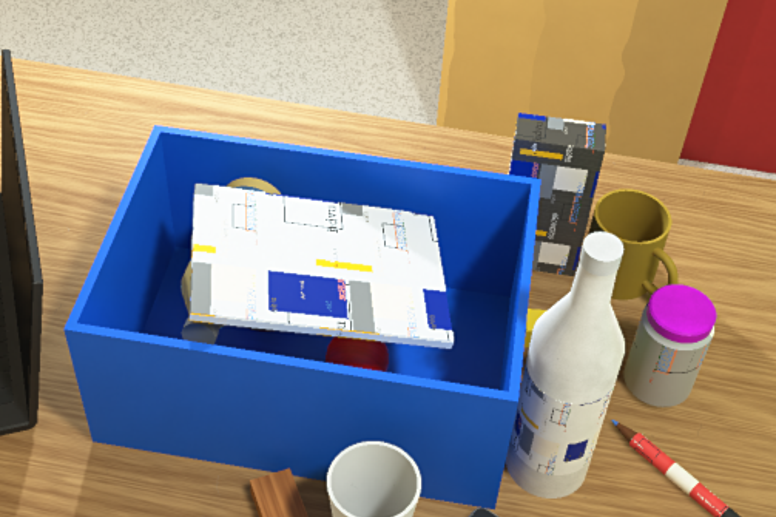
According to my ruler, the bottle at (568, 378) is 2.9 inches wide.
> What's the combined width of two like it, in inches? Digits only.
5.8
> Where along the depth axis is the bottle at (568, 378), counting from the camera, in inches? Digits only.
37.4
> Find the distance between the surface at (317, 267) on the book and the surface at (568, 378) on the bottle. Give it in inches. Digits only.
9.9
